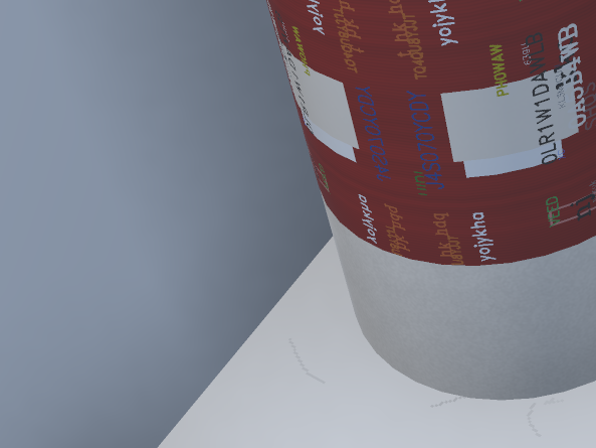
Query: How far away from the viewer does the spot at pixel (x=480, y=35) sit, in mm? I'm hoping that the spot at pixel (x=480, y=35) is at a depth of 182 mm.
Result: around 220 mm
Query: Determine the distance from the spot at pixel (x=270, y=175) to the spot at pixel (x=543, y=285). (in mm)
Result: around 73 mm
